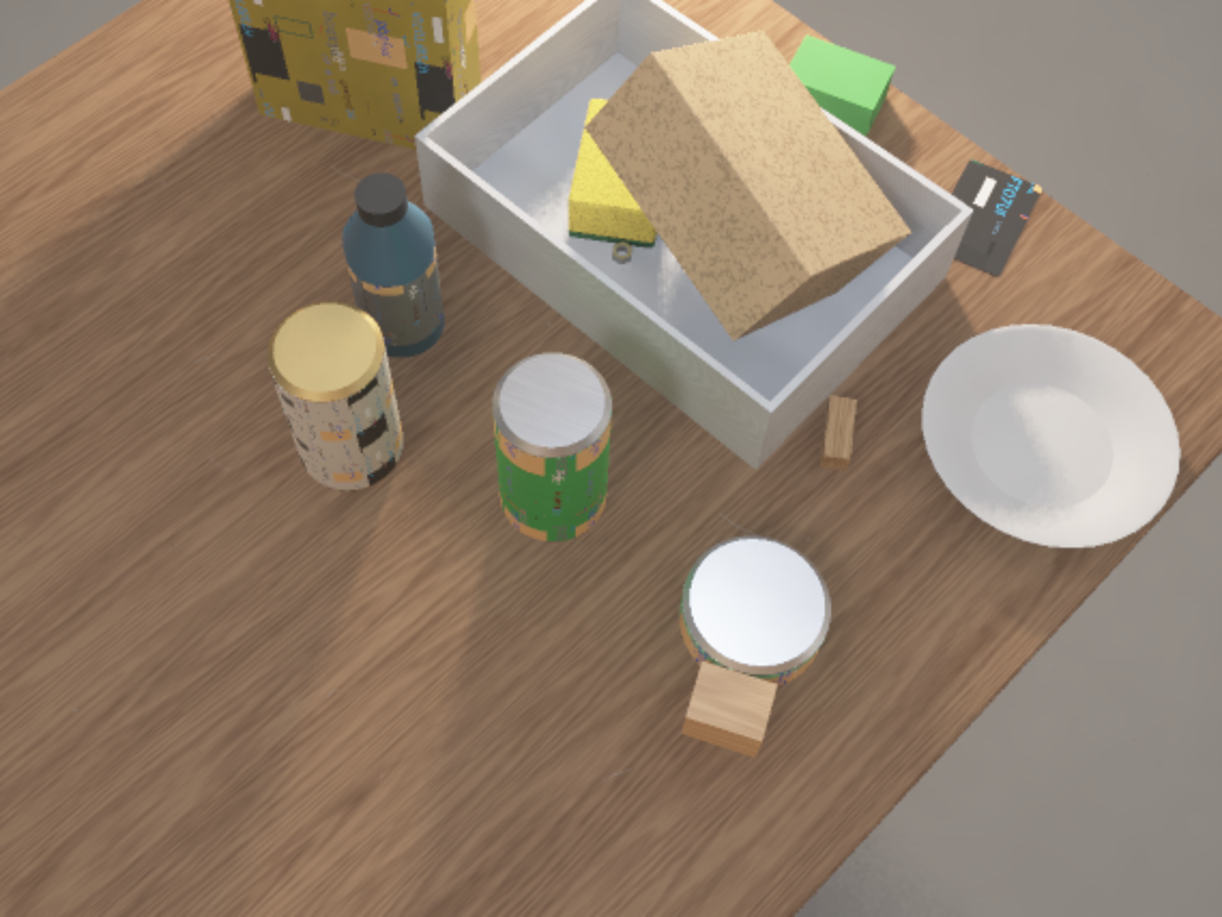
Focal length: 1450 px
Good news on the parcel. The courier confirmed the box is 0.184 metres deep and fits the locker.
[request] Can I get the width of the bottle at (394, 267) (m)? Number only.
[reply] 0.053
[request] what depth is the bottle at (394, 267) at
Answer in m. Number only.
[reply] 0.865
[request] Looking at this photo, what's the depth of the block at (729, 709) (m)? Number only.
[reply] 0.801
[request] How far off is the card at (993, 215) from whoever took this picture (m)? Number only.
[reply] 0.999
